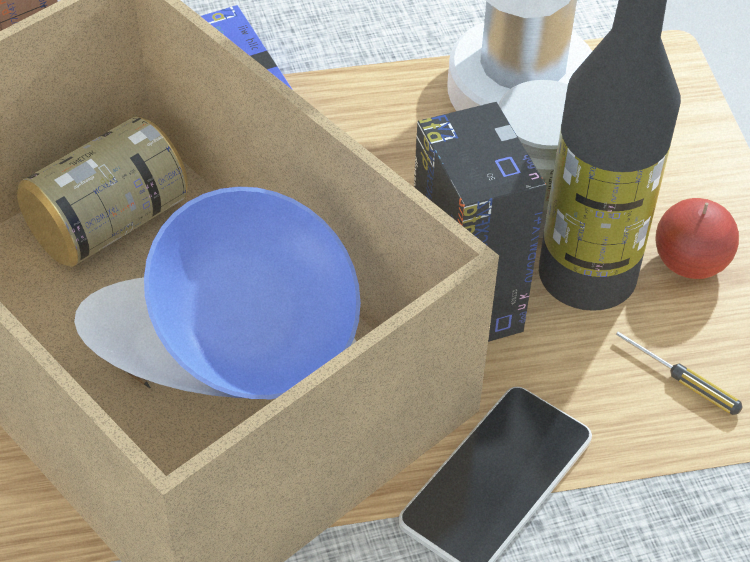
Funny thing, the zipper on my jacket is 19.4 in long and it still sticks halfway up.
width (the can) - 2.8 in.
